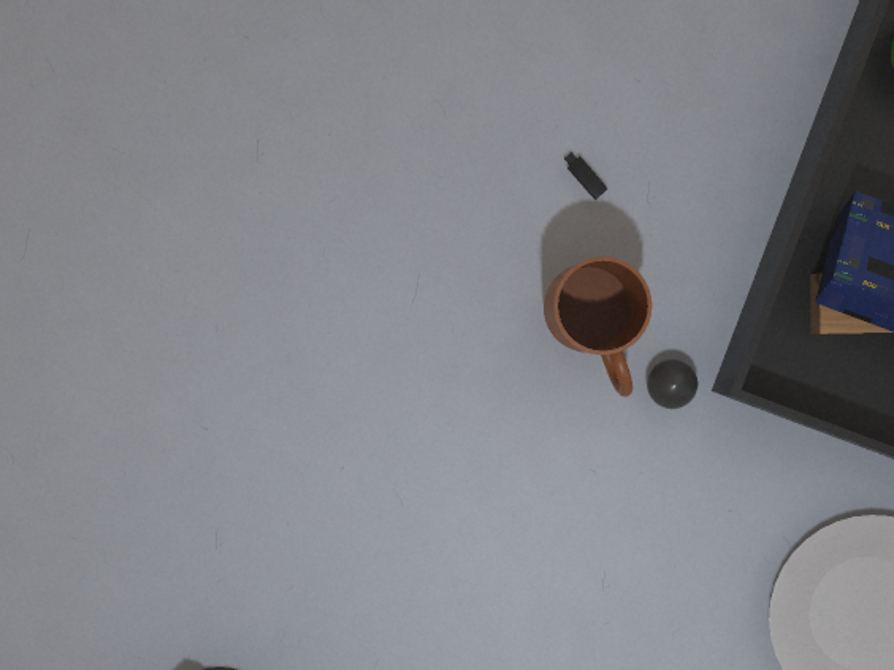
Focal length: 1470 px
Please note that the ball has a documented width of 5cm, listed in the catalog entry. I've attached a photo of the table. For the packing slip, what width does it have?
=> 5cm.
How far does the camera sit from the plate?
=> 156.1cm.
